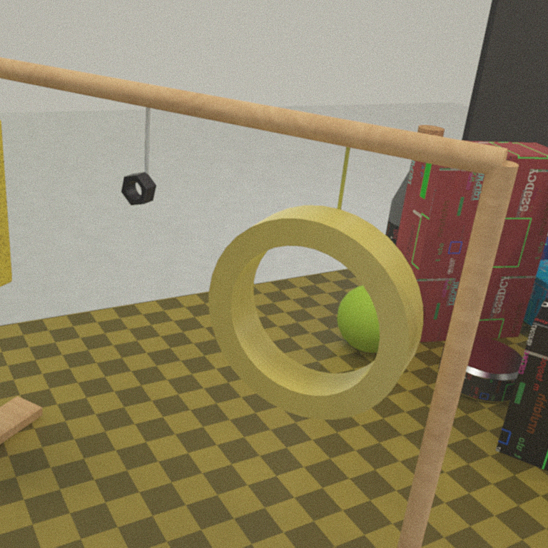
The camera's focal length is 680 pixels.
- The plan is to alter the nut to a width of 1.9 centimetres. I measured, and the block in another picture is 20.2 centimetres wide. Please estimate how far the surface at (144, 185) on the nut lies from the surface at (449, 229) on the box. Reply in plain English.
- I'd say 47 centimetres.
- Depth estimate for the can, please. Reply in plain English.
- Estimated at 67.8 centimetres.
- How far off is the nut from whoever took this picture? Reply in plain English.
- Around 35.7 centimetres.
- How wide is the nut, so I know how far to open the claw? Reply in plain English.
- It's about 2 centimetres across.
